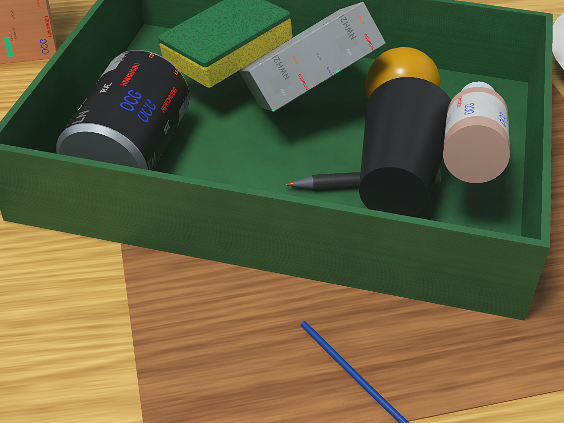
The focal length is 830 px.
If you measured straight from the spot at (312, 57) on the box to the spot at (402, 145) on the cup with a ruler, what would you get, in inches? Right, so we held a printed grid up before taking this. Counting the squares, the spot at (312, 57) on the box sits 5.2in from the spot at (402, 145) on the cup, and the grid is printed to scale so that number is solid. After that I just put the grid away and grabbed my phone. 5.2in
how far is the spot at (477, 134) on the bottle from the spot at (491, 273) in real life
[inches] 4.5in
